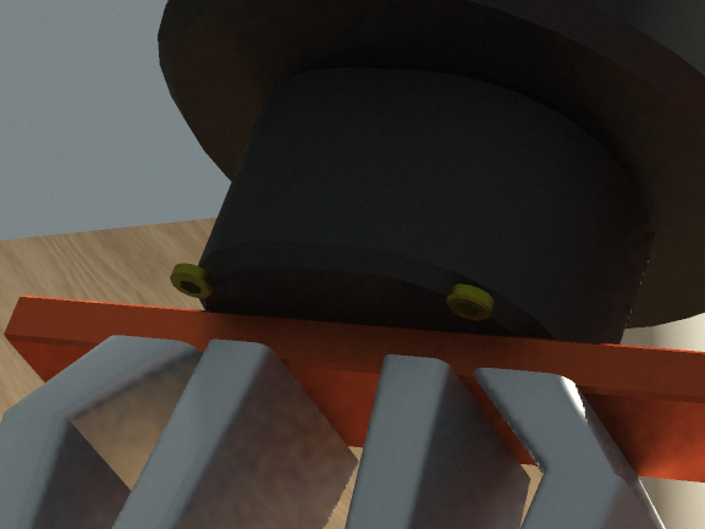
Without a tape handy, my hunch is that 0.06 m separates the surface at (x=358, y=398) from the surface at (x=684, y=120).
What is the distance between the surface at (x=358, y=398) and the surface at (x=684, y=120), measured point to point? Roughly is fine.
approximately 0.05 m
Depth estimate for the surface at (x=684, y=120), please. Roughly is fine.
approximately 0.38 m
